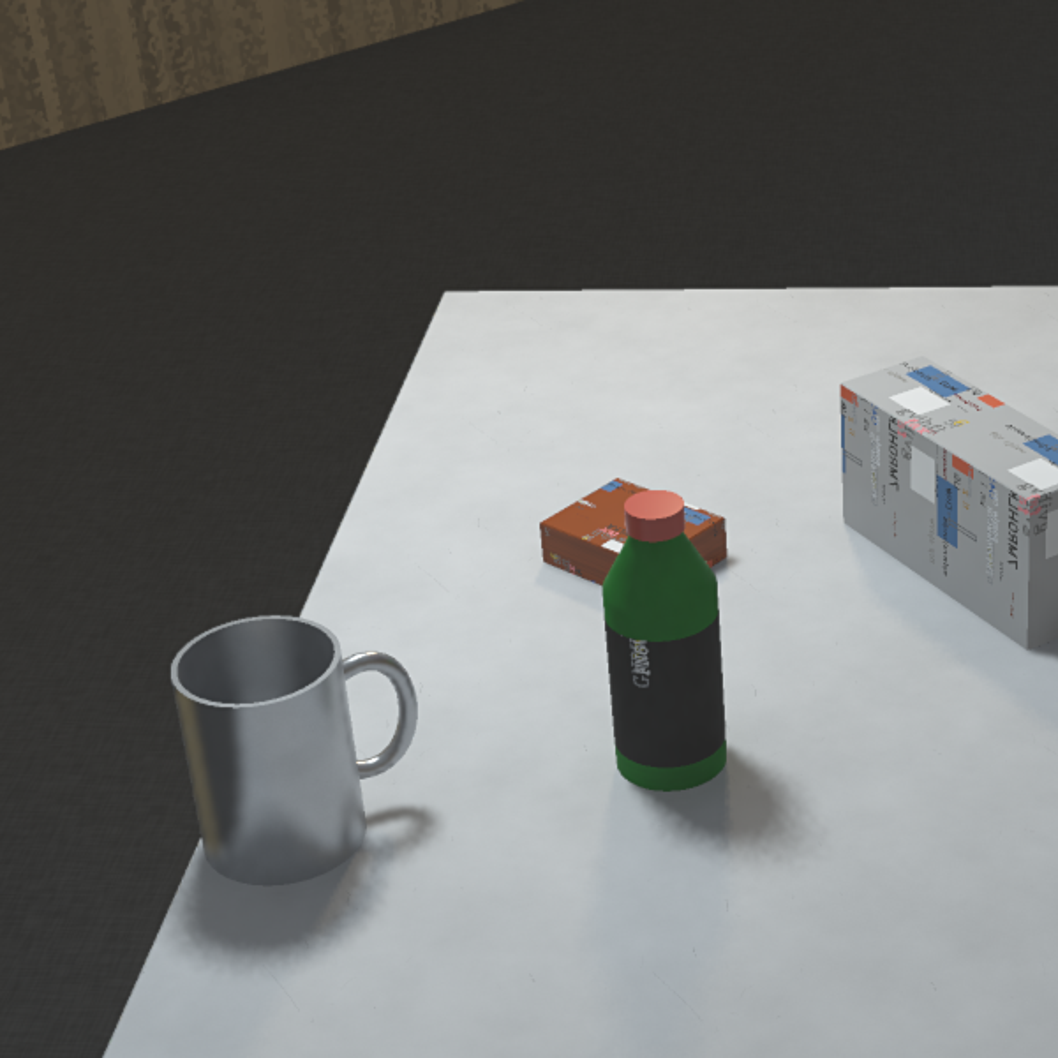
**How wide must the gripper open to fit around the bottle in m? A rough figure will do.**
0.06 meters.

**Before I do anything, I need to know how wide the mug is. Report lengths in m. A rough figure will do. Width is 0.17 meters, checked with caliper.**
0.17 meters.

